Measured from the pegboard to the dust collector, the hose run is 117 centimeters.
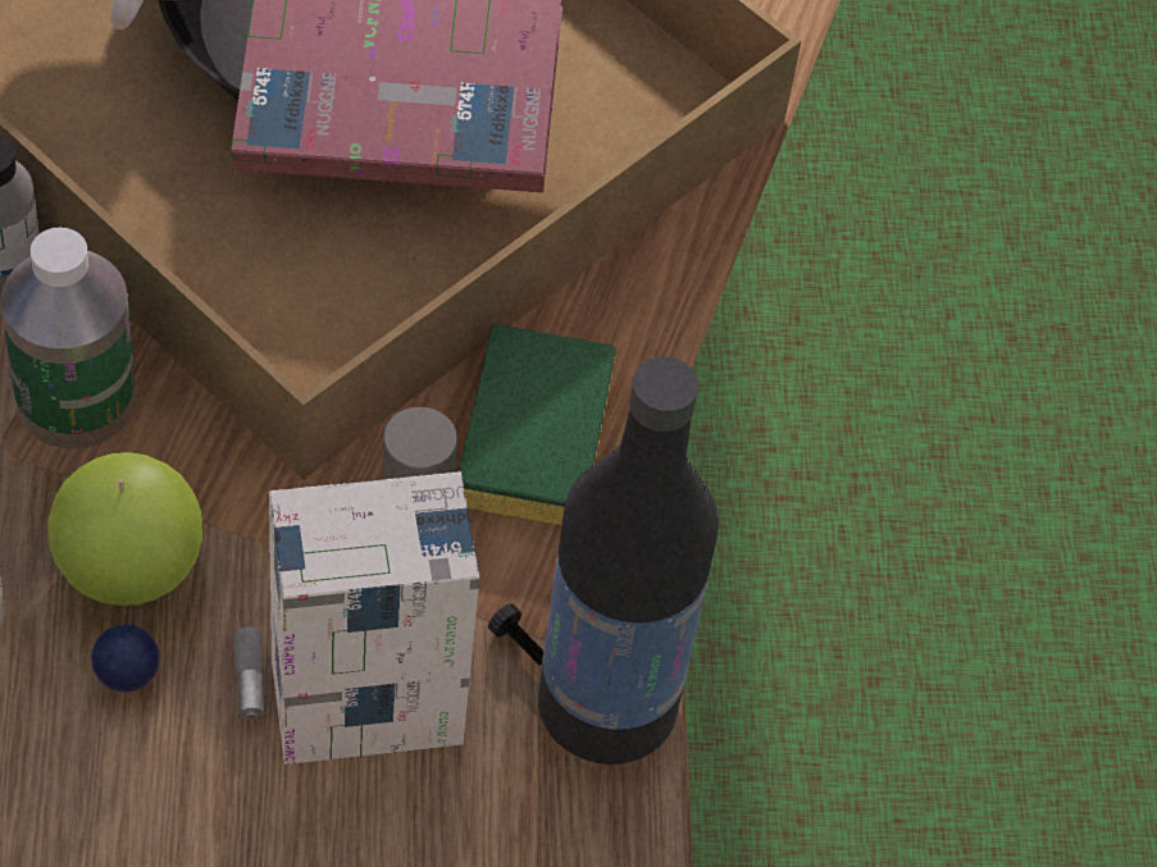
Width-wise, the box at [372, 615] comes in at 10 centimeters.
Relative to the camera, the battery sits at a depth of 155 centimeters.
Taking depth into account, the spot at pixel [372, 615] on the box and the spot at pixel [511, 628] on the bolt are 17 centimeters apart.
